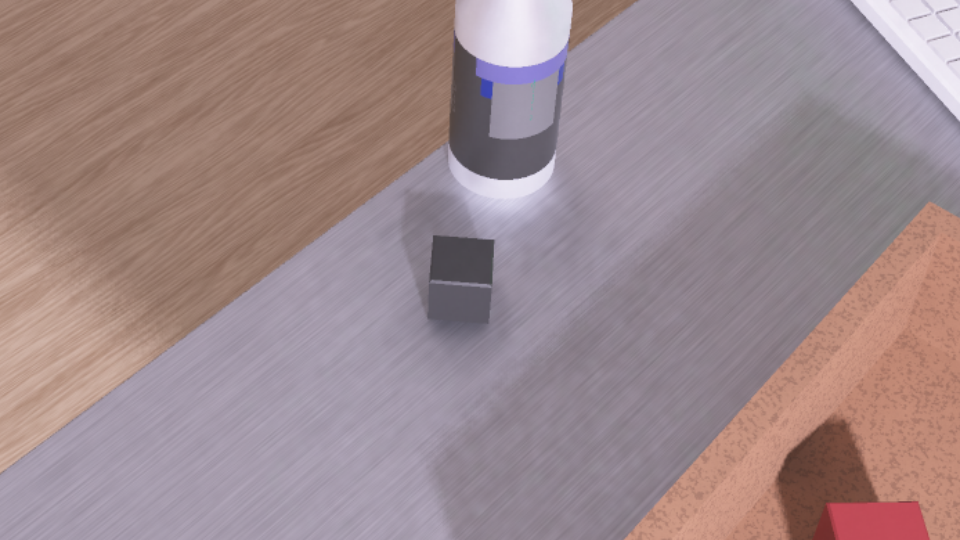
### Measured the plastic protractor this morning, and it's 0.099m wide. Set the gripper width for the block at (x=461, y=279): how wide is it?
Just about 0.03m.

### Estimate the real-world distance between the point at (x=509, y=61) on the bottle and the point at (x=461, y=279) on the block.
They're about 0.108m apart.

